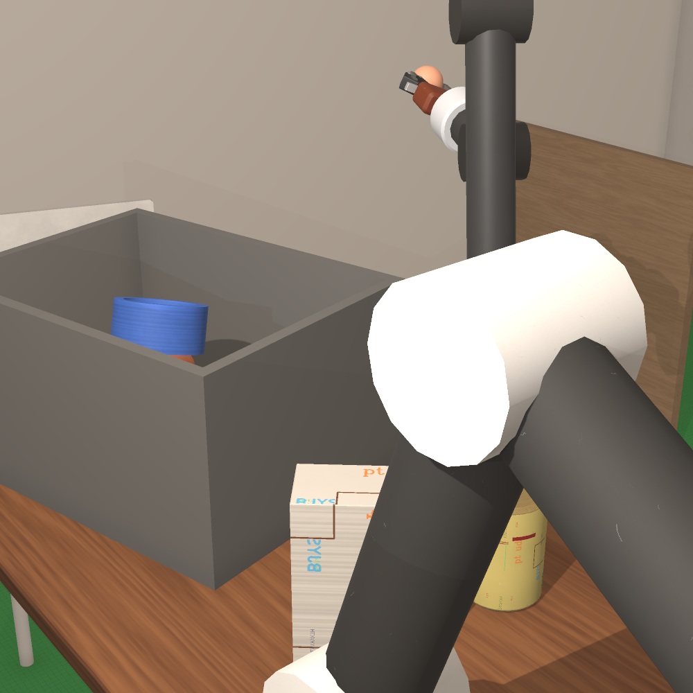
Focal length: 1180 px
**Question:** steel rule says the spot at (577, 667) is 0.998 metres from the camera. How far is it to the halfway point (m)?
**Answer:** 0.499

